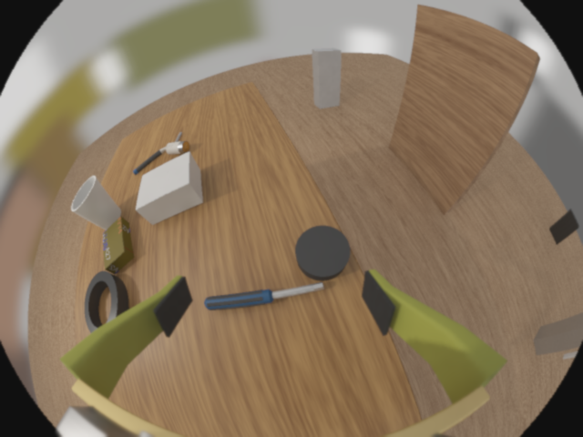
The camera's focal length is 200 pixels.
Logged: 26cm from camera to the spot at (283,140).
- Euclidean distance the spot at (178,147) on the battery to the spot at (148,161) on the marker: 7.5cm
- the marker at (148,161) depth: 27.4cm
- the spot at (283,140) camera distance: 26cm
